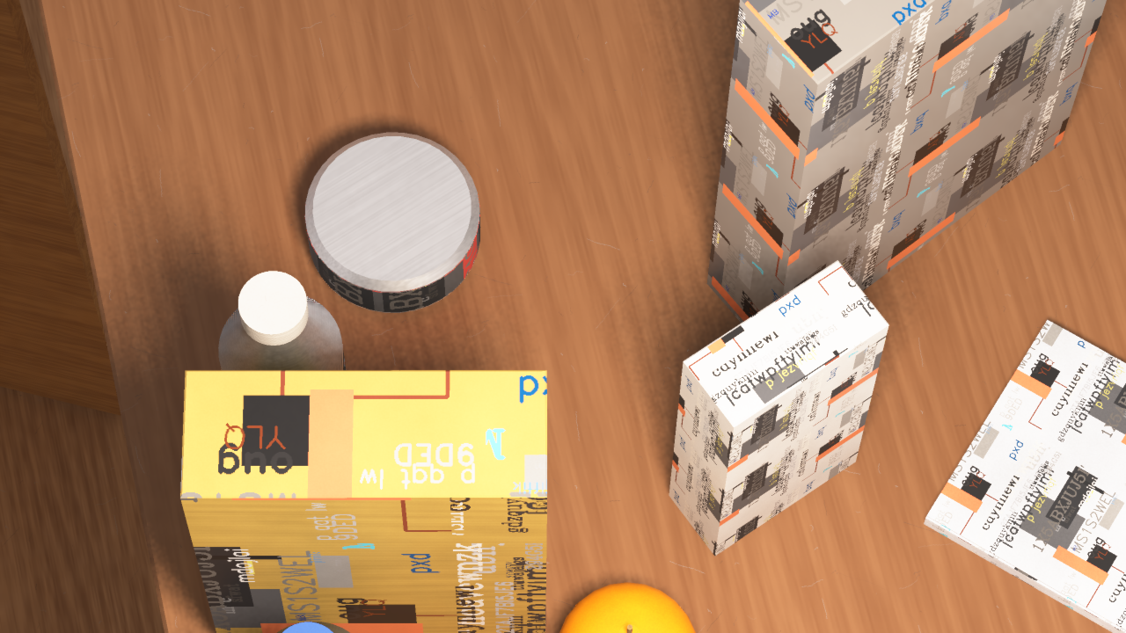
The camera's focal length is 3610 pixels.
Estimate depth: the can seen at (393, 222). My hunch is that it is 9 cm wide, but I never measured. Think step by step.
Physical size ≈ 8.4 cm
Opposite edges: (305, 222), (479, 222)
Size in the image = 479 − 305 = 174 px
Distance from the camera = focal length × physical size / size in the image = 3610 × 8.4 / 174 = 174.3 cm
